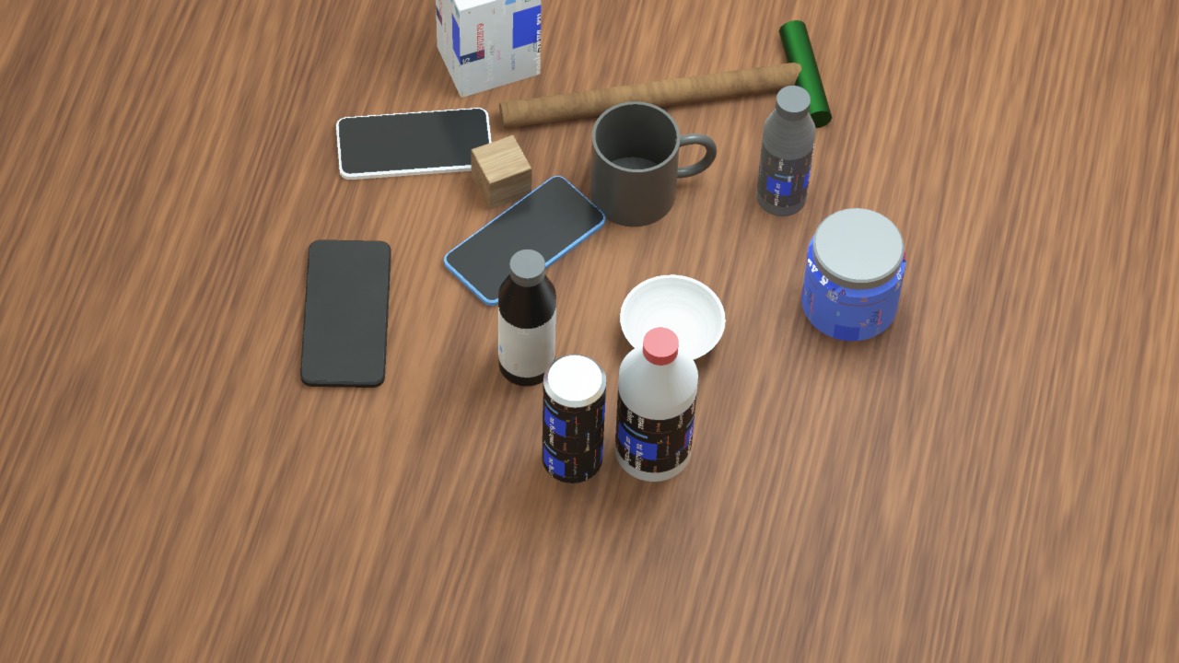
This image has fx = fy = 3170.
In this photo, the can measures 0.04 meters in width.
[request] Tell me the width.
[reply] 0.04 meters.
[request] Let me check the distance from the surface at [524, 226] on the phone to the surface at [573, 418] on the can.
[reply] 0.23 meters.
